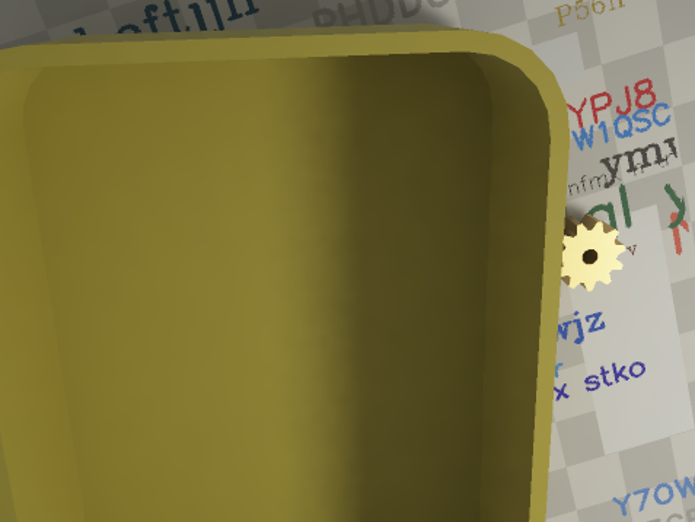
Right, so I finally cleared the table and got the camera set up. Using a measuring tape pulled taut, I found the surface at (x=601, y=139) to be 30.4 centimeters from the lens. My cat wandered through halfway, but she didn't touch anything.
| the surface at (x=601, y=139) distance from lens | 30.4 centimeters. |
